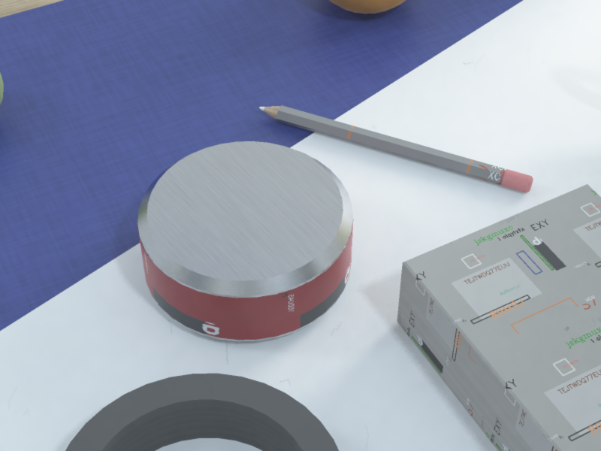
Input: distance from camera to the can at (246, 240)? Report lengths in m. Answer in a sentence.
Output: The depth is 0.449 metres.
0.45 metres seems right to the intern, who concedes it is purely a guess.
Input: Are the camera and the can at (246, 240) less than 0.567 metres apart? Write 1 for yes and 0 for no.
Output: 1
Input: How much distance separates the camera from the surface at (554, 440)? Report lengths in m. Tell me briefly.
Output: About 0.385 metres from the camera.
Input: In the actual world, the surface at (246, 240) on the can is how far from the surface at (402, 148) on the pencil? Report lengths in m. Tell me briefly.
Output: Somewhere around 0.111 metres.
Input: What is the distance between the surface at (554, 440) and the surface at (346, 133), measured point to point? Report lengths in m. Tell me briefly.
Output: About 0.197 metres.
